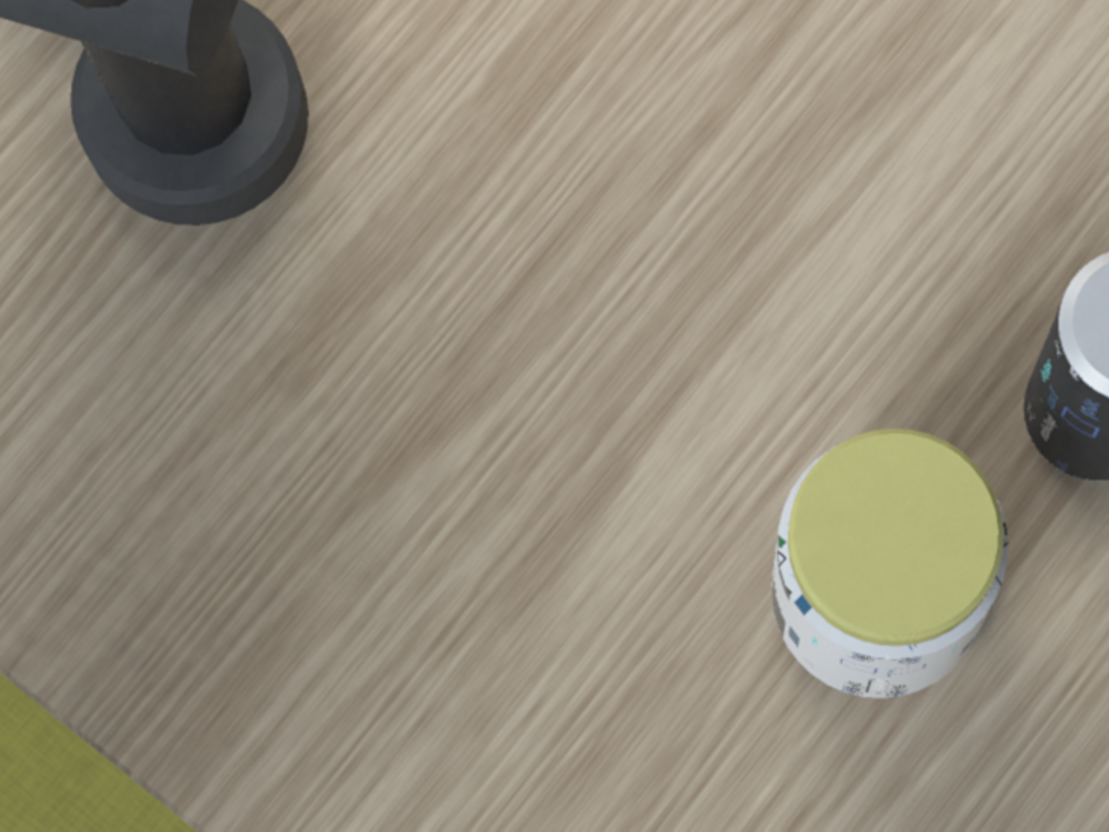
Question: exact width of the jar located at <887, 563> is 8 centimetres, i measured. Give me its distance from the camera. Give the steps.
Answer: Real size = 8.0 cm, as given
Opposite edges: (784, 511), (987, 613)
Size in the image = sqrt((987 - 784)**2 + (613 - 511)**2) = 227 px
Focal length ~ 3430 px
Depth = focal length * real size / size in the image = 3430 * 8.0 / 227 = 120.9 cm
